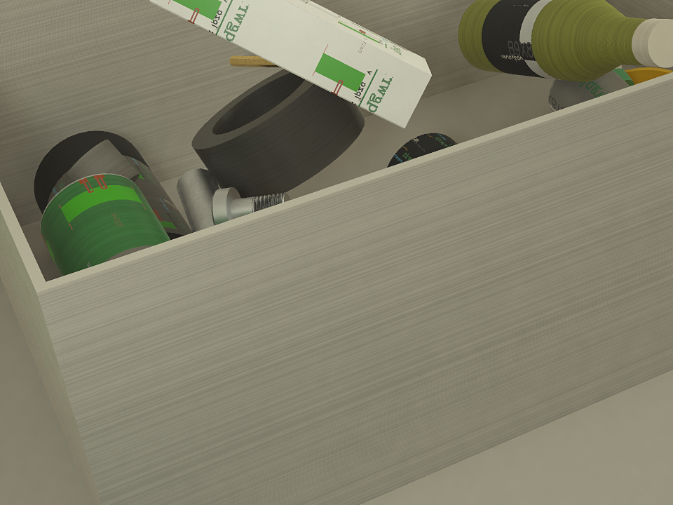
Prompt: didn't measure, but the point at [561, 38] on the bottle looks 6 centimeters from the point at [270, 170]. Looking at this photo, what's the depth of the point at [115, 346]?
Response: About 53 centimeters.

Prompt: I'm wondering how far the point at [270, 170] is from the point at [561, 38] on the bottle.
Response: About 22 centimeters.

